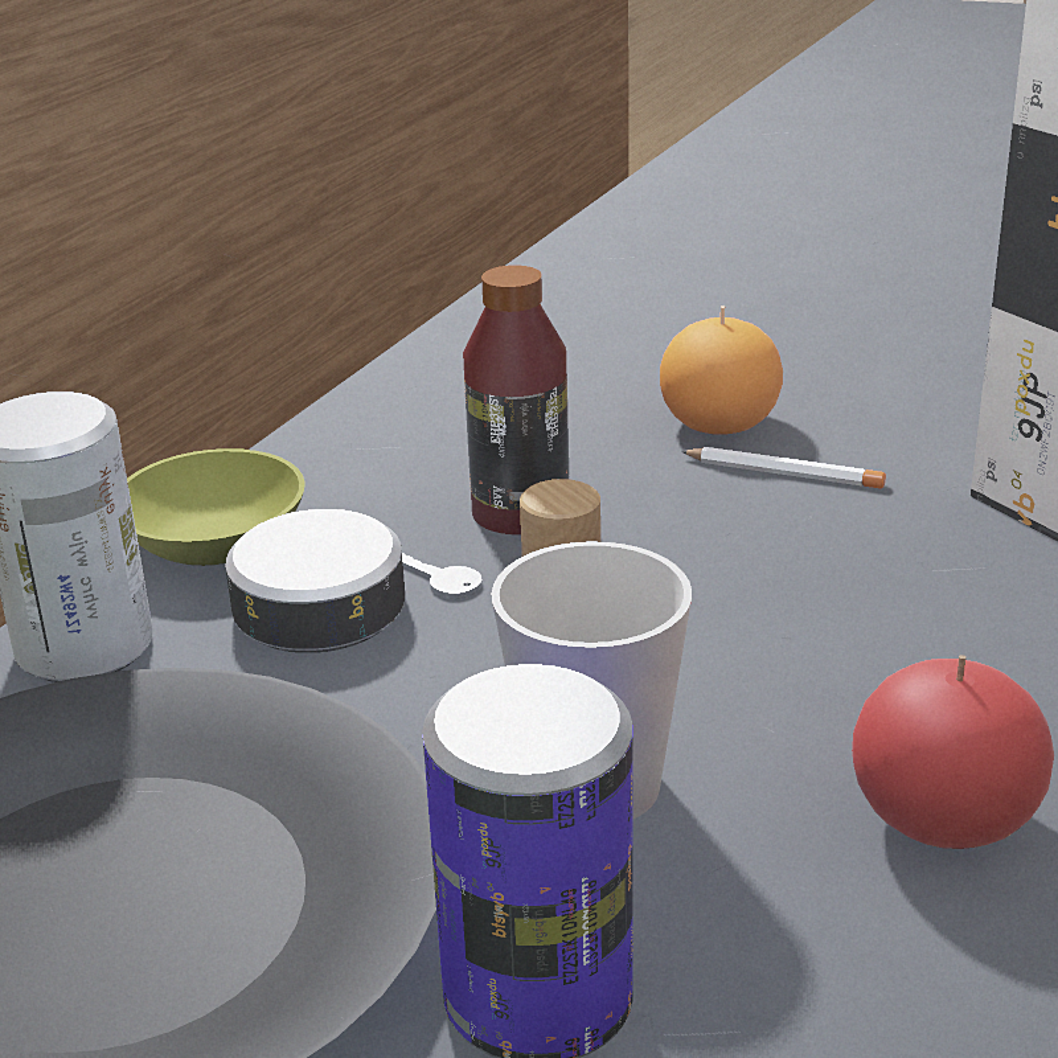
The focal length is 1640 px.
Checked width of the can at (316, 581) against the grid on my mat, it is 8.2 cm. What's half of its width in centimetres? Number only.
4.1
